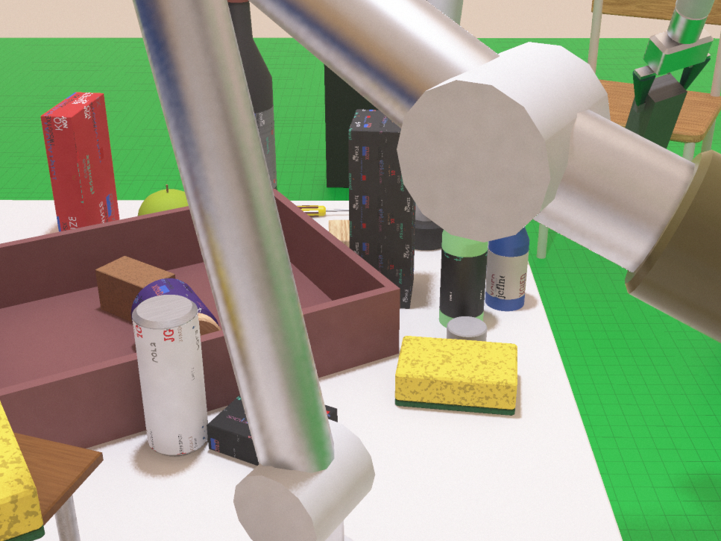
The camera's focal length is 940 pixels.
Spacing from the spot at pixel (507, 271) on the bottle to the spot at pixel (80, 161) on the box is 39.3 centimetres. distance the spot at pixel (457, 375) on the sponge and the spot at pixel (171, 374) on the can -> ~19.5 centimetres.
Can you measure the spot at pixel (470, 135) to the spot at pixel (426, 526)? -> ~34.1 centimetres.
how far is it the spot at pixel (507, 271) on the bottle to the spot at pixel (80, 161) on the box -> 39.3 centimetres.
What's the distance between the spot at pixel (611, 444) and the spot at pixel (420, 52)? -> ~135.5 centimetres.
